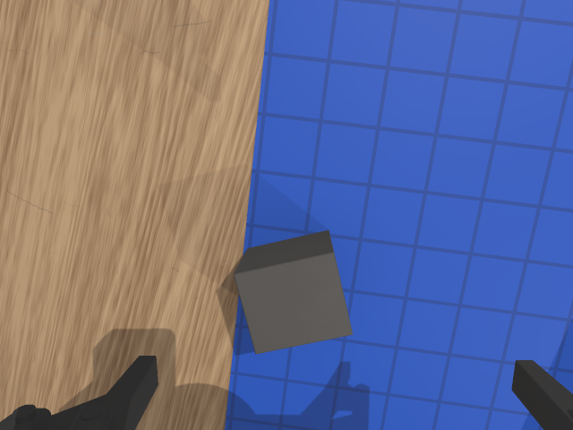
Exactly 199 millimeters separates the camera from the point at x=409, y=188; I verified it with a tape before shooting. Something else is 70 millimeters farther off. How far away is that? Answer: 269 millimeters
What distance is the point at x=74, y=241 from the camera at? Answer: ~213 millimeters
